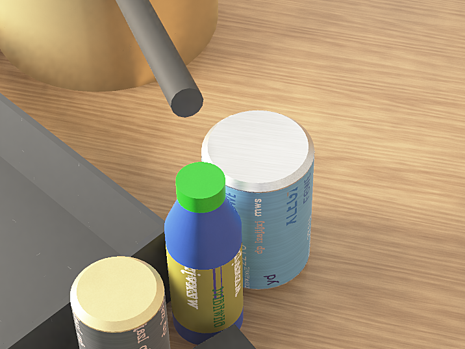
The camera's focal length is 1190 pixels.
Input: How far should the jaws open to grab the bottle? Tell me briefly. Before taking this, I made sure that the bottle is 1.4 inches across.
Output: 1.4 inches wide.
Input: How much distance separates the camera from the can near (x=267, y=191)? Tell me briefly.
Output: 22.2 inches.
